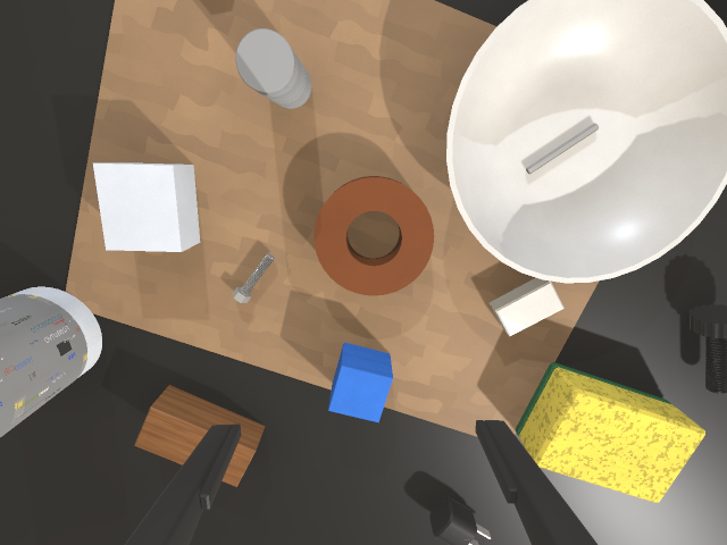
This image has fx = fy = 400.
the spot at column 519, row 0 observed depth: 21.6 cm
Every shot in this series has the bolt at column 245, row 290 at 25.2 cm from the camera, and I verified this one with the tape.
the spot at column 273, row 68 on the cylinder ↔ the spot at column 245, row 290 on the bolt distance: 13.1 cm
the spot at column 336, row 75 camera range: 22.5 cm
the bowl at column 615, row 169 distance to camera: 23.4 cm
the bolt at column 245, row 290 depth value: 25.2 cm
